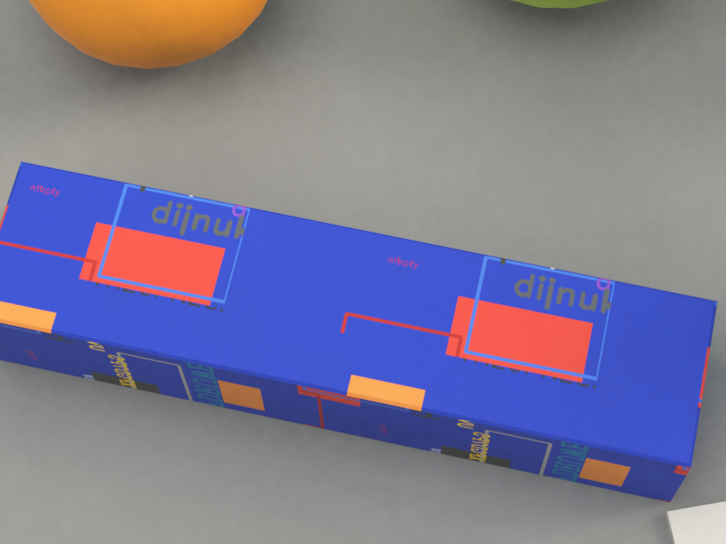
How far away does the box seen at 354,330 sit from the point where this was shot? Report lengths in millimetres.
approximately 446 millimeters
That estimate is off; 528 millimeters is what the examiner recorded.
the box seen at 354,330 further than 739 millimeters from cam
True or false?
false
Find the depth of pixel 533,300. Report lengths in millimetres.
approximately 531 millimeters
